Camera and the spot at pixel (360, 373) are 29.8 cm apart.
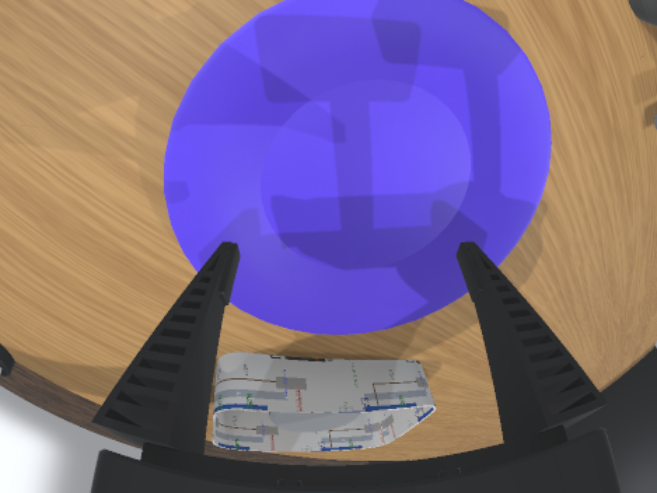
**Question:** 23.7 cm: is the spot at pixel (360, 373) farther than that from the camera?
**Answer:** Yep

